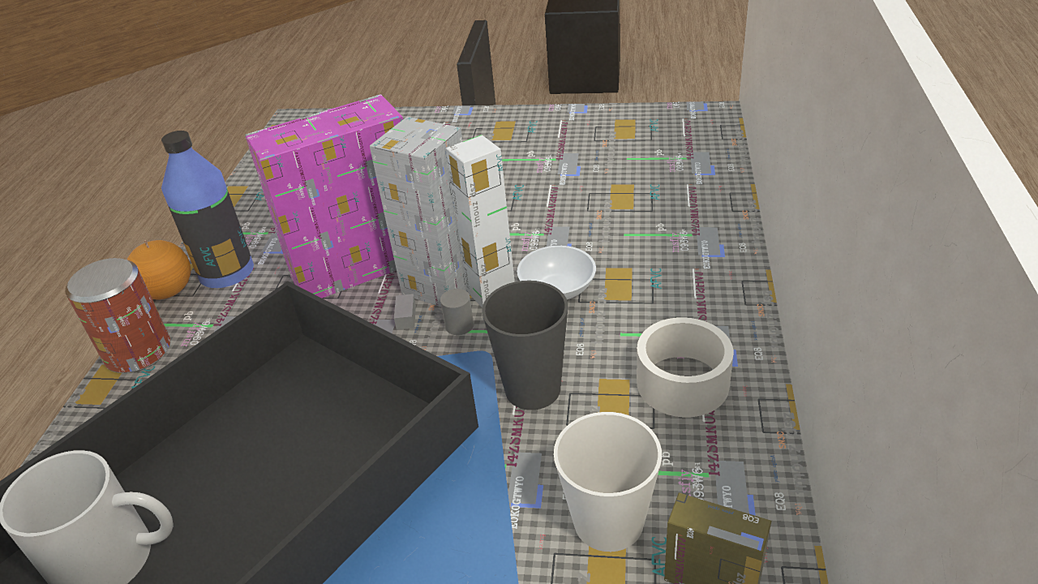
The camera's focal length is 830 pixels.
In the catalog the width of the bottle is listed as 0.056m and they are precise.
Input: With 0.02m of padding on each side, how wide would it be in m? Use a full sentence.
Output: It works out to 0.096m.
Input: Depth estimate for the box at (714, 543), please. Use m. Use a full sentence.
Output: The distance between the lens and the box at (714, 543) is 0.514m.
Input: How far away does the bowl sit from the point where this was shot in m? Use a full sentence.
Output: The distance between the lens and the bowl is 0.827m.
